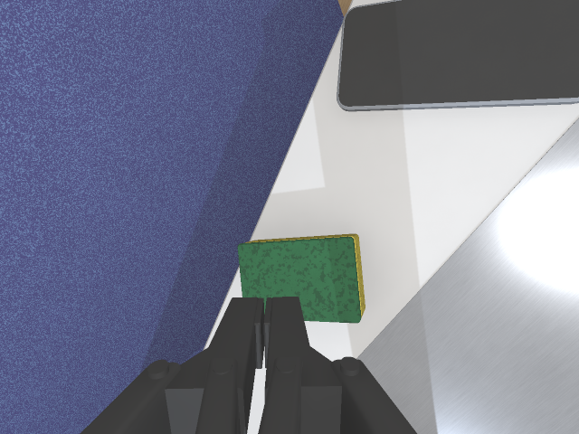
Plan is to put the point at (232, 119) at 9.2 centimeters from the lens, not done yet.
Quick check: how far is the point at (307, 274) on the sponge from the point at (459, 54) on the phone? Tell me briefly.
18.4 centimeters or so.

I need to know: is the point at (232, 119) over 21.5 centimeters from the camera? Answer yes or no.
Yes

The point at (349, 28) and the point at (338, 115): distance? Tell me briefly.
Close to 6.3 centimeters.

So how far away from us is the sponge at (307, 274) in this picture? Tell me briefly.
It's about 22.6 centimeters away.

